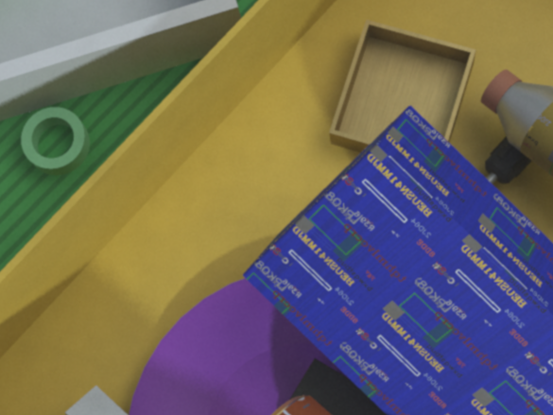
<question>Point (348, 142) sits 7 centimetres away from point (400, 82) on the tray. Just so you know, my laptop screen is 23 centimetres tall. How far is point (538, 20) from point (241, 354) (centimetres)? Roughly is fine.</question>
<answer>36 centimetres</answer>
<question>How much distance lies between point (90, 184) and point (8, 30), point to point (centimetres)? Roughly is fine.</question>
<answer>23 centimetres</answer>
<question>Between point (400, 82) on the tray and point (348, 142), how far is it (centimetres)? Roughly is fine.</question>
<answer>7 centimetres</answer>
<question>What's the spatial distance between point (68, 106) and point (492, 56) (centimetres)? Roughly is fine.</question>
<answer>35 centimetres</answer>
